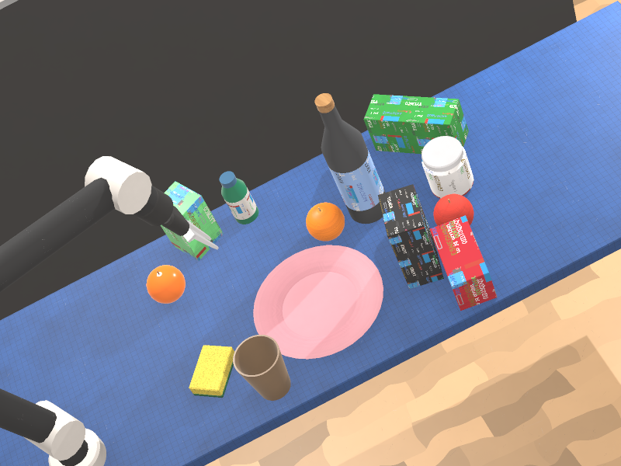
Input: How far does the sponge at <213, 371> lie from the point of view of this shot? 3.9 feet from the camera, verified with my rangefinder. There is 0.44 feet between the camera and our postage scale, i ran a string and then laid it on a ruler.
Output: You said it's 3.9 feet.
